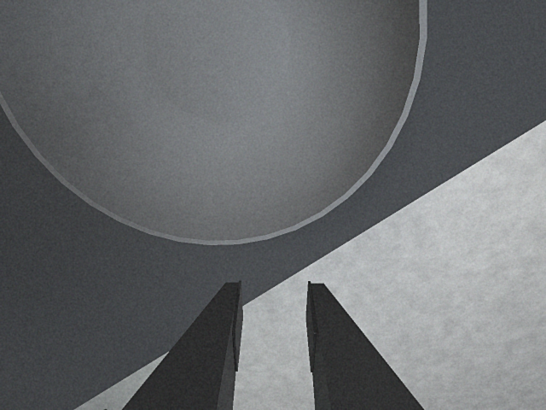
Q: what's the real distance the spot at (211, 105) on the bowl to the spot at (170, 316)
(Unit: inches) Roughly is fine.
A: Estimated: 7 inches.
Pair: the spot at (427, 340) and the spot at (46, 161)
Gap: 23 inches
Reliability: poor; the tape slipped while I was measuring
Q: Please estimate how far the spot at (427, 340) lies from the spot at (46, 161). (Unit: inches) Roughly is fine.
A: ~72 inches
